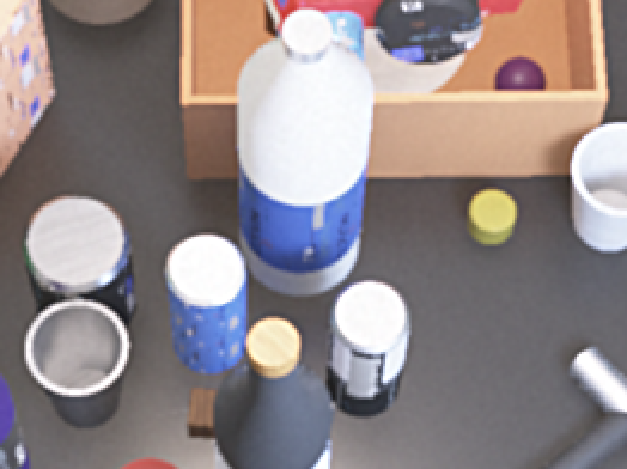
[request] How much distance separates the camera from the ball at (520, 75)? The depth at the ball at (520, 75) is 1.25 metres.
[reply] 1.25 metres
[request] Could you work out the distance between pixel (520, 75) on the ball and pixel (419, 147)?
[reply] 0.07 metres
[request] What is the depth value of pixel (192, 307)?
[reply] 1.12 metres
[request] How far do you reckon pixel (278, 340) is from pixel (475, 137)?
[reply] 0.28 metres
